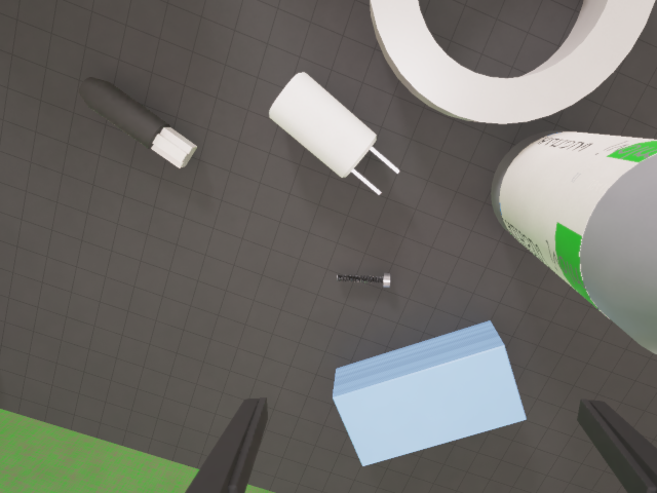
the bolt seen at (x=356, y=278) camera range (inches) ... 9
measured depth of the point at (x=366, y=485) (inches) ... 11
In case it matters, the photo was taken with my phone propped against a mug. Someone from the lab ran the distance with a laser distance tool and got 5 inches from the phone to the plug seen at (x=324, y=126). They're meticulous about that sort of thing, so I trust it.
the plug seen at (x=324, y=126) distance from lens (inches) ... 5
